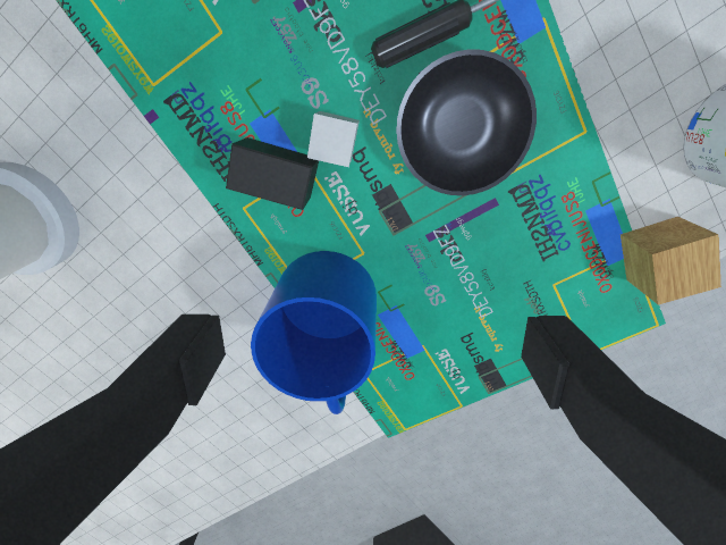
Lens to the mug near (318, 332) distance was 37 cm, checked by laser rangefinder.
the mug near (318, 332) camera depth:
37 cm
